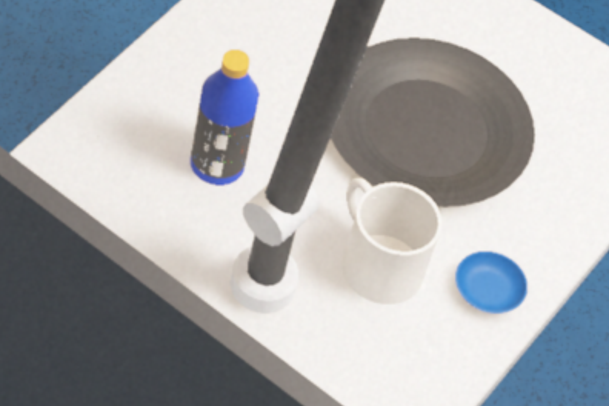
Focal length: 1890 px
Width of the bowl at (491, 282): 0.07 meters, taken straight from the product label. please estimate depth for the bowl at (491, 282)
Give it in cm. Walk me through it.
Real size = 7.0 cm (as stated)
Endpoints: (455, 282), (526, 282)
Size in pixels = 526 - 455 = 71 px
Distance from the camera = focal length * real size / size in pixels = 1890 * 7.0 / 71 = 186.3 cm
